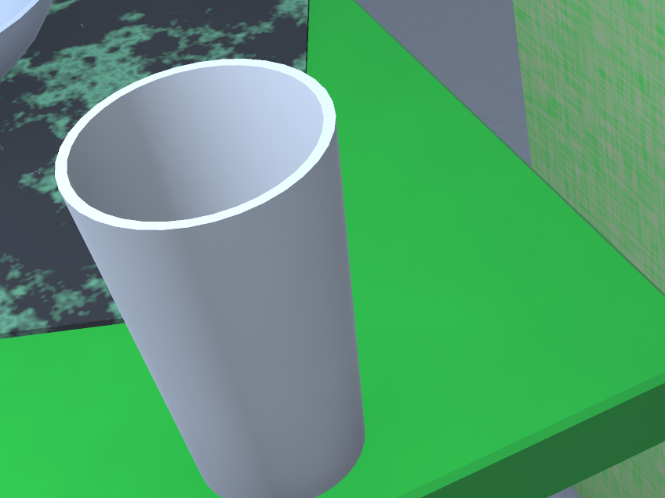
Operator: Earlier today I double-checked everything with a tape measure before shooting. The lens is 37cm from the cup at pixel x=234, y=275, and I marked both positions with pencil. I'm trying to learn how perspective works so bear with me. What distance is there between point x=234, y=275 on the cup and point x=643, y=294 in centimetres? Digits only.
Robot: 15.7
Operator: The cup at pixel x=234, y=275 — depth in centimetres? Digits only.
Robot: 37
